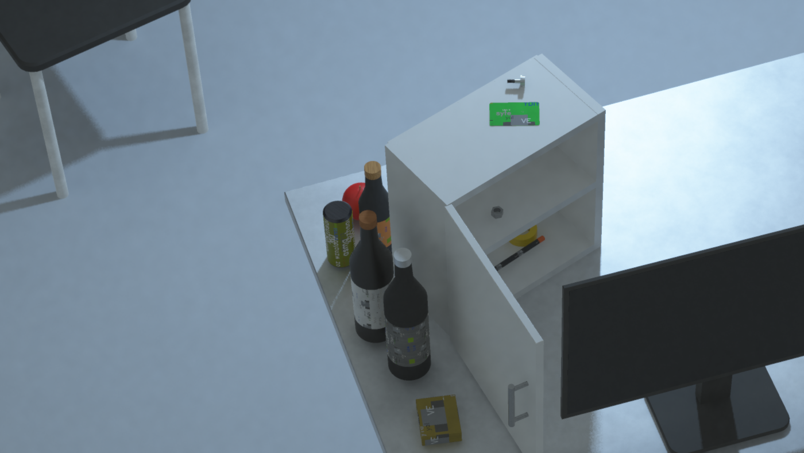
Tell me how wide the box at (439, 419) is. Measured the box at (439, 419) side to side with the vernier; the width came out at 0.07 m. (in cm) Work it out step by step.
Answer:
Actual size = 7.0 cm (given)
So the width is 7.0 cm.
